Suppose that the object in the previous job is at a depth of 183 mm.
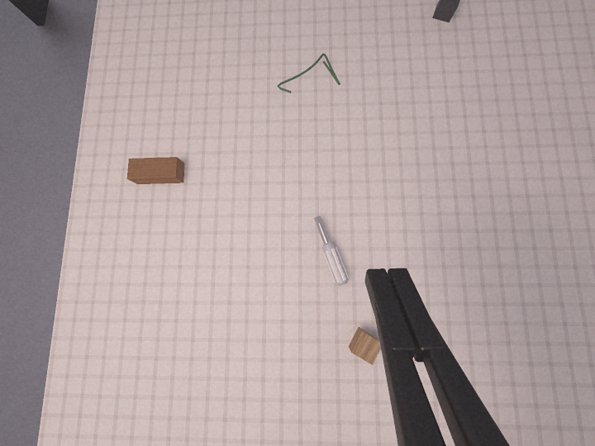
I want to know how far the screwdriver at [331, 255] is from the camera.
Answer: 370 mm.
